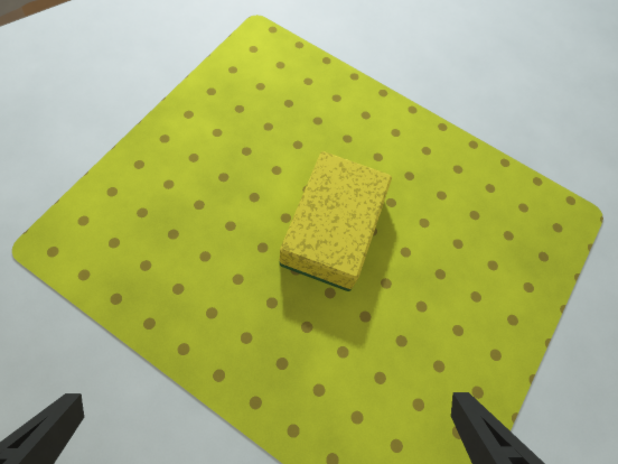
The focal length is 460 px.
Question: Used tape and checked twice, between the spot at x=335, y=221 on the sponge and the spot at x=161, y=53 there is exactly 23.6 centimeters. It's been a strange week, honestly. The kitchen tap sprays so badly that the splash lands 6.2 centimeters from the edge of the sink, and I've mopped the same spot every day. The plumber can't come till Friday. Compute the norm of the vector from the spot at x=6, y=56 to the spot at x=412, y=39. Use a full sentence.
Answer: Measured in 3D, the distance from the spot at x=6, y=56 to the spot at x=412, y=39 is 37.2 centimeters.

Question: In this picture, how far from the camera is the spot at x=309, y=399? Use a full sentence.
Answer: In camera coordinates, the spot at x=309, y=399 has a depth of 30.8 centimeters.

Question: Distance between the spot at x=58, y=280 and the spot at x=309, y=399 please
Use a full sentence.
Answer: Taking depth into account, the spot at x=58, y=280 and the spot at x=309, y=399 are 19.7 centimeters apart.

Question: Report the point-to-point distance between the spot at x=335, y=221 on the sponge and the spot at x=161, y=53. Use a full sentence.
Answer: Measured point to point, the spot at x=335, y=221 on the sponge and the spot at x=161, y=53 are 23.6 centimeters apart.

